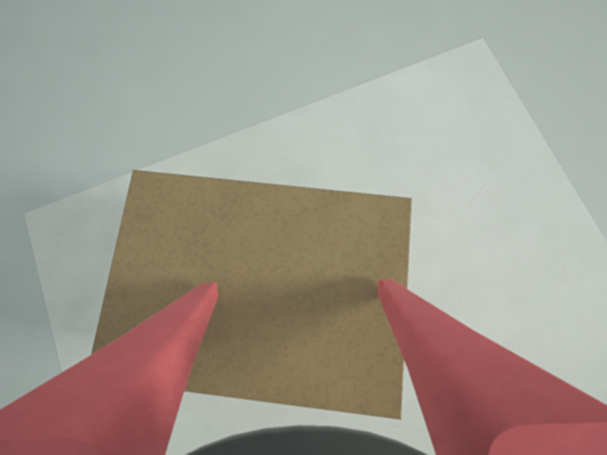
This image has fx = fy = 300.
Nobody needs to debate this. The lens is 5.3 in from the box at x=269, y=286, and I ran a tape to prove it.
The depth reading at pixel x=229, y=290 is 5.3 in.
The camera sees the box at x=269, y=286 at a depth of 5.3 in.
